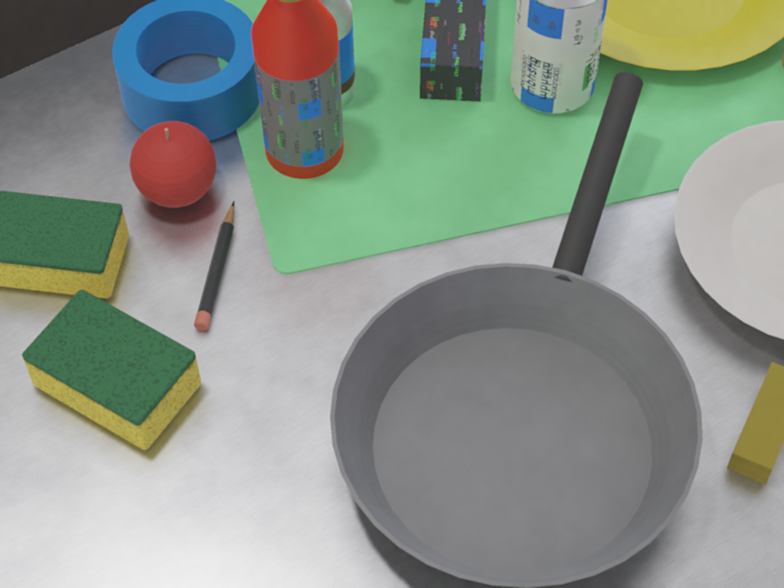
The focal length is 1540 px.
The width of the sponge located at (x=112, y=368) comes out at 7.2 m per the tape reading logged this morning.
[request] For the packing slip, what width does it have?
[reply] 7.2 m can't be right. It looks like about 7.2cm.
